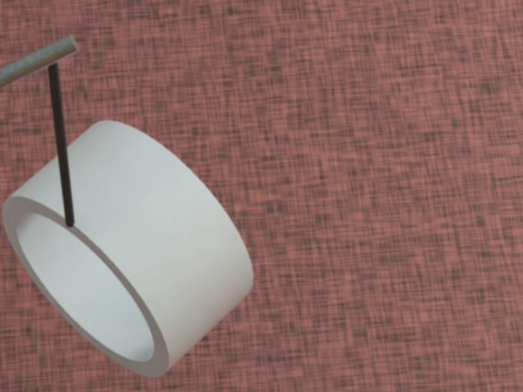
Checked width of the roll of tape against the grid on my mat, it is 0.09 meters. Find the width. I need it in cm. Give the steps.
Real size ≈ 9.0 cm (from the question)
Answer: 9.0 cm
